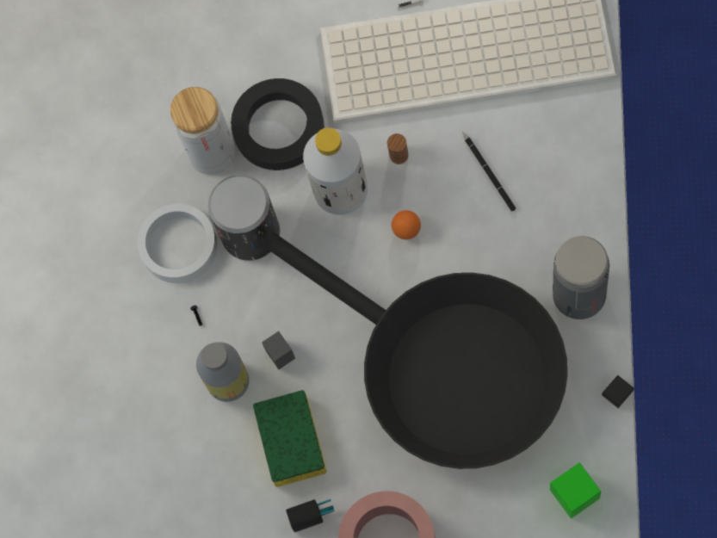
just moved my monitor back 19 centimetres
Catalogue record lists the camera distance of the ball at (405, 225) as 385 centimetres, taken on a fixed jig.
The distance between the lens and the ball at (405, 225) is 385 centimetres.
